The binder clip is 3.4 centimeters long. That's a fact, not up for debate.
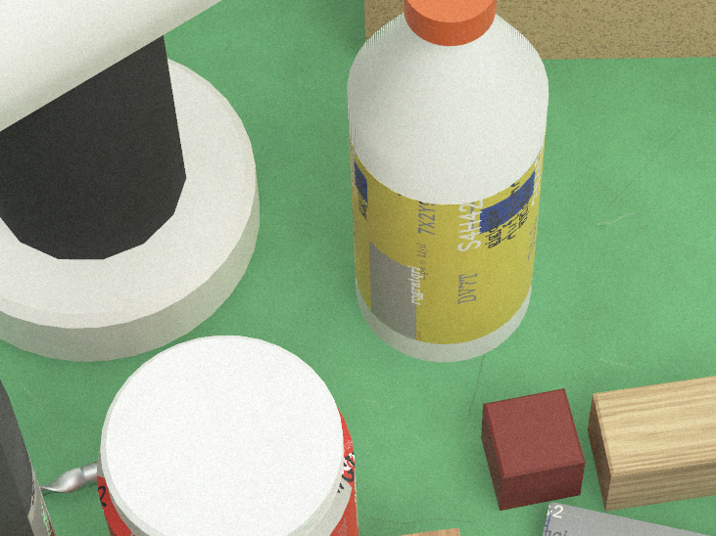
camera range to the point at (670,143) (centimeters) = 94.4
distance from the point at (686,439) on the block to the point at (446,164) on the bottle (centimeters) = 14.7
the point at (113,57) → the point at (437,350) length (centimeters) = 19.3
